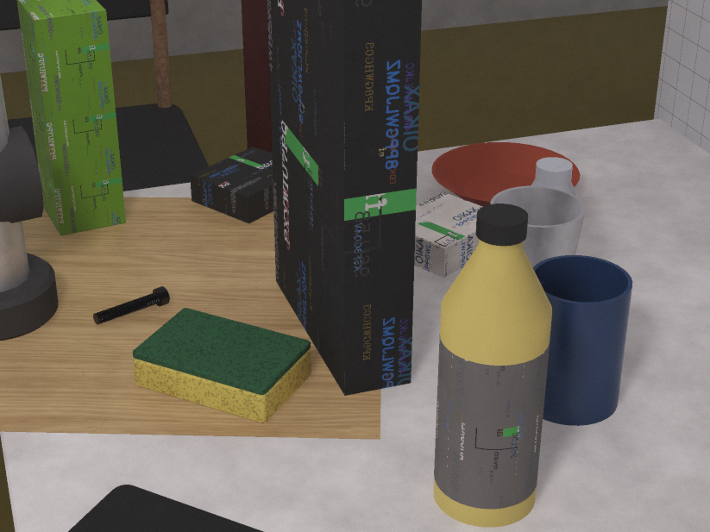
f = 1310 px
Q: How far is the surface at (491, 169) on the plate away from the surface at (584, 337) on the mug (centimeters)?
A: 43.5 centimeters
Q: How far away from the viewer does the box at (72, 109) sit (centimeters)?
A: 114.9 centimeters
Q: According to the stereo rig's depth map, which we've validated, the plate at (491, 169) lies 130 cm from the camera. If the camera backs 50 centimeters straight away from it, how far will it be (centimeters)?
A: 180 centimeters
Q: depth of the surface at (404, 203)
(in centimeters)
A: 90 centimeters
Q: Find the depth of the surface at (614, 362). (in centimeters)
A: 91.6 centimeters
